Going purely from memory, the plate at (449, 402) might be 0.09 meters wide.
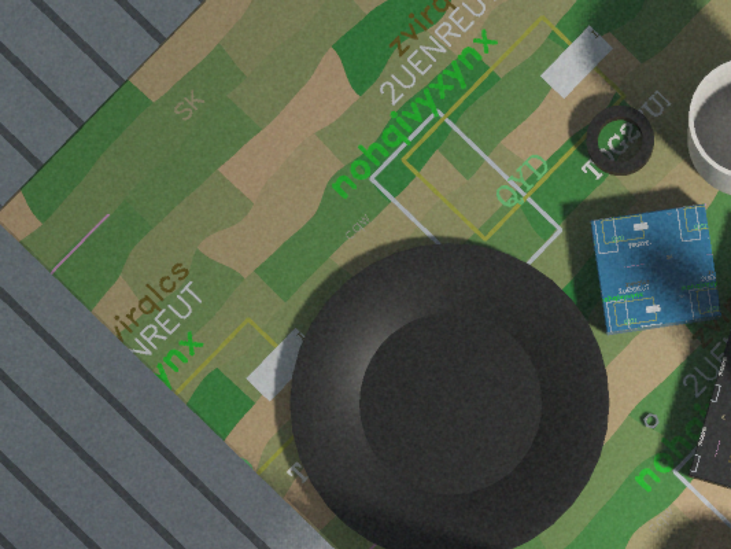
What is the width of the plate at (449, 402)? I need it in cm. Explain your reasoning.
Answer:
Distance from the camera ≈ 242.1 cm
Edge pixels: (337, 515), (562, 290)
Size in the image = sqrt((562 - 337)^2 + (515 - 290)^2) = 318 px
Focal length ≈ 3450 px
Physical size = distance from the camera * size in the image / focal length = 242.1 * 318 / 3450 = 22.3 cm
